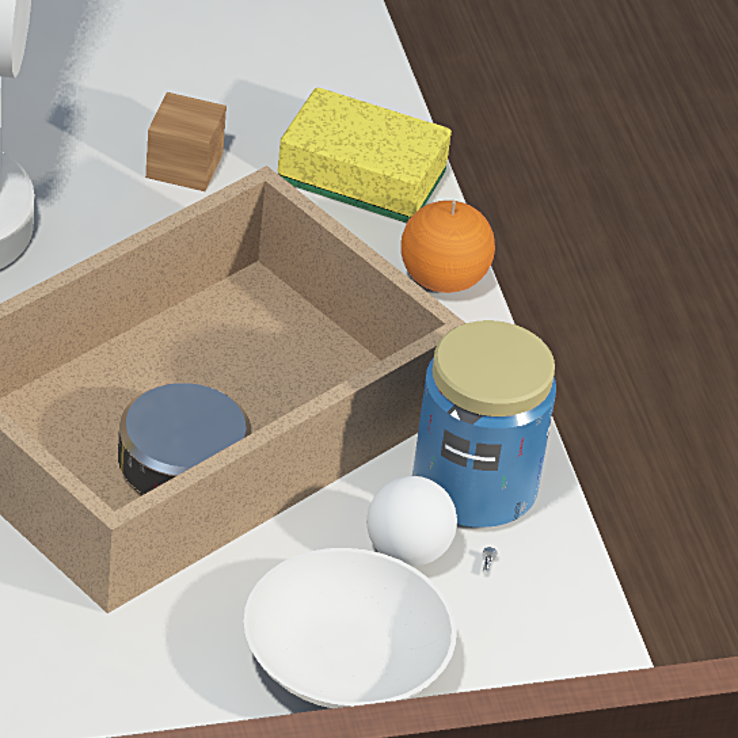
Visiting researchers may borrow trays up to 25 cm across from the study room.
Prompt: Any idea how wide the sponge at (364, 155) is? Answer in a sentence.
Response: For the sponge at (364, 155), the width is 8 cm.

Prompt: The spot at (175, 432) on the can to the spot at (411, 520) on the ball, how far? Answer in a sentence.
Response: The straight-line distance between the spot at (175, 432) on the can and the spot at (411, 520) on the ball is 17 cm.

